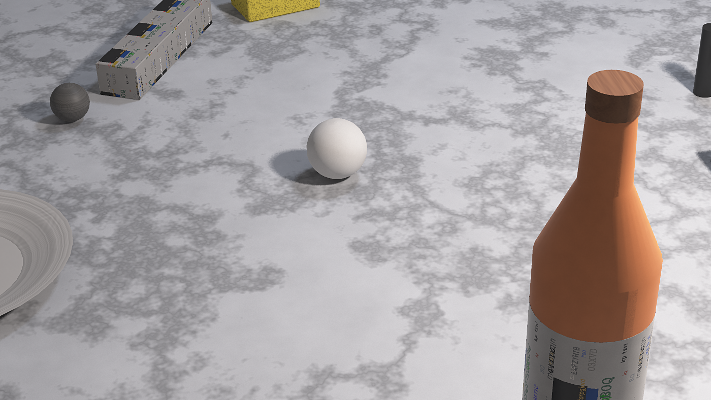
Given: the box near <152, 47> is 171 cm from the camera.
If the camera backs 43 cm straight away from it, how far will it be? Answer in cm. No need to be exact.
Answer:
214 cm
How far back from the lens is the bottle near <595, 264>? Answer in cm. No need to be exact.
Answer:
90 cm
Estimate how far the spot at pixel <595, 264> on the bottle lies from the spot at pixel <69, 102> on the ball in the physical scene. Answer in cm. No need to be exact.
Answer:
92 cm
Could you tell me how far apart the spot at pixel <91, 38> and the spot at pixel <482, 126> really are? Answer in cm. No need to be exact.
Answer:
64 cm
